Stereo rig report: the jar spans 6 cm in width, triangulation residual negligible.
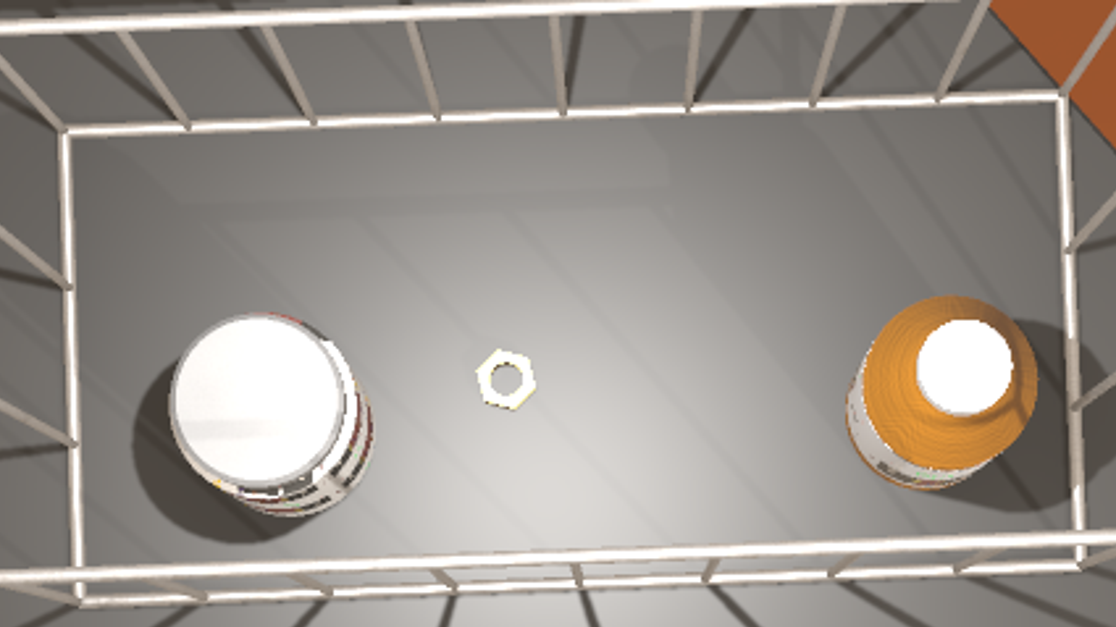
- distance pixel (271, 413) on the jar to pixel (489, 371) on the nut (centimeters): 14
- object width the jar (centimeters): 6
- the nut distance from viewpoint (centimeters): 131
